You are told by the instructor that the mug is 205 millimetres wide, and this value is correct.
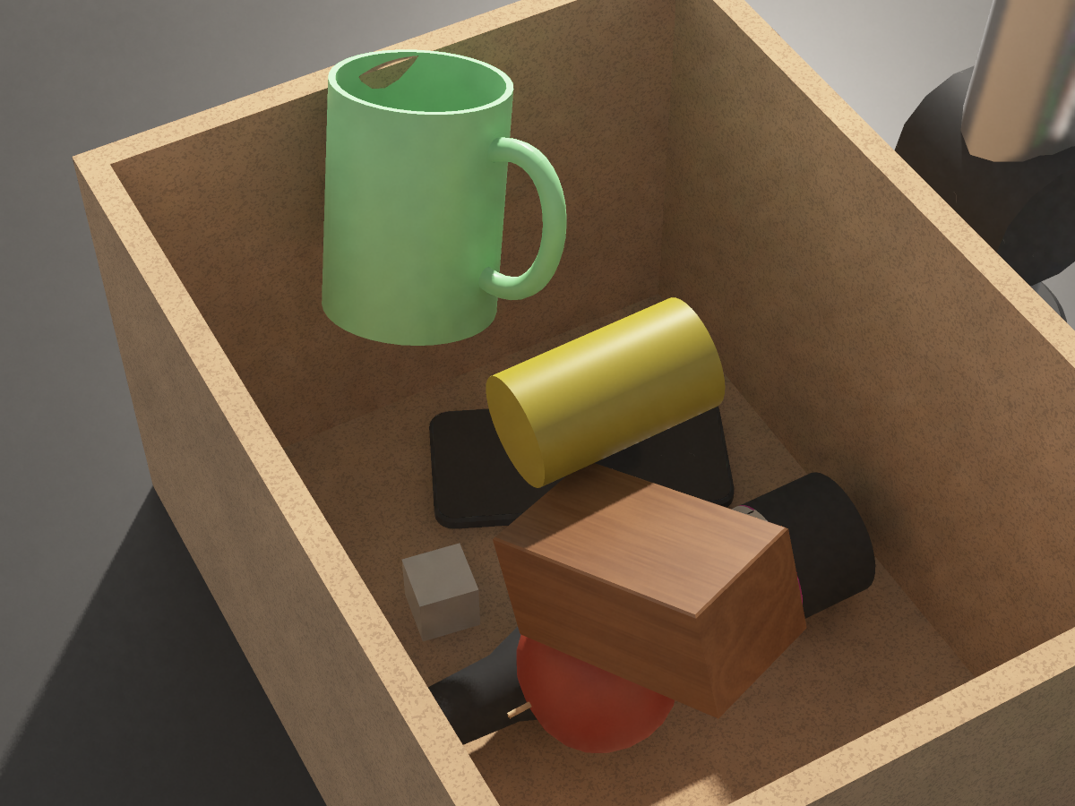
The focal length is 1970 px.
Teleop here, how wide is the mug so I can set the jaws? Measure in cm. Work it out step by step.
True size = 20.5 cm (as stated)
No estimate is needed, so the answer is 20.5 cm.
